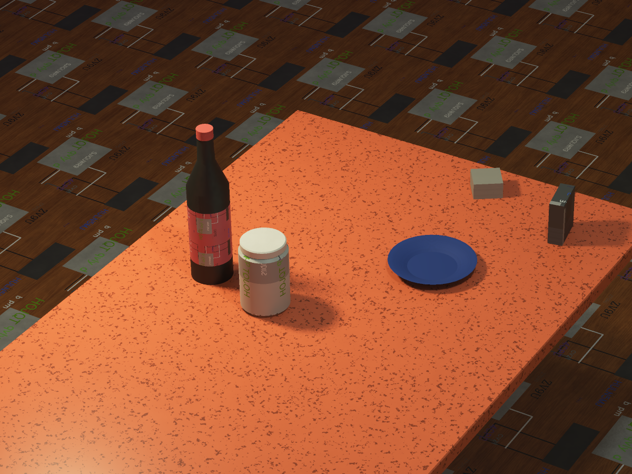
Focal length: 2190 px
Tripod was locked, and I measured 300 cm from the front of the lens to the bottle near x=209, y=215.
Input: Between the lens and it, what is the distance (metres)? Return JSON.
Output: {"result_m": 3}
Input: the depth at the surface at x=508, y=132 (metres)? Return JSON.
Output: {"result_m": 4.56}
